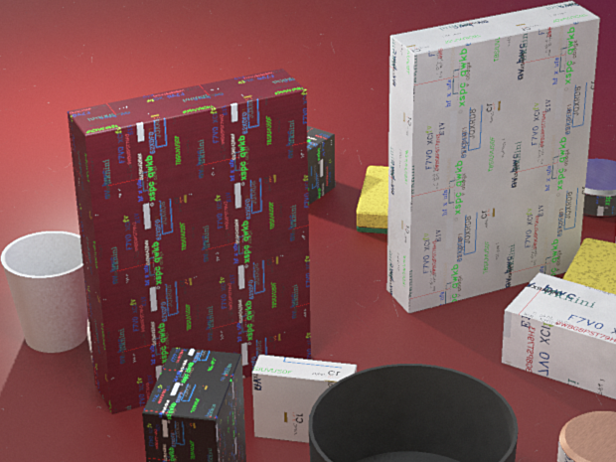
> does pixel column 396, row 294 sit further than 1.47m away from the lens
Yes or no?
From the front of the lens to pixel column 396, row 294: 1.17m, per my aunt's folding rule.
no
